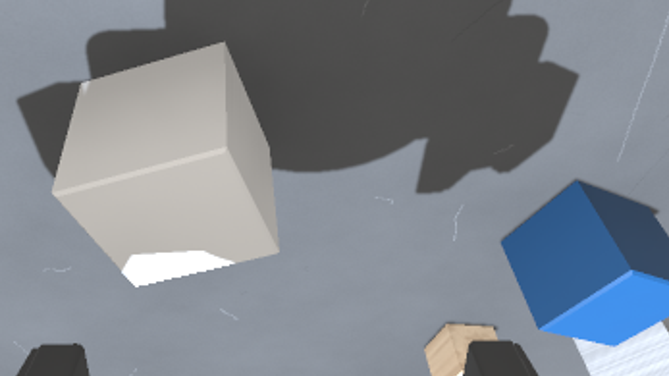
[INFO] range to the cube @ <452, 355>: 0.255 m.
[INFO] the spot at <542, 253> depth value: 0.201 m.
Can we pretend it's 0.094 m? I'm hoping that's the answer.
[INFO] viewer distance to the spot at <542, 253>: 0.201 m.
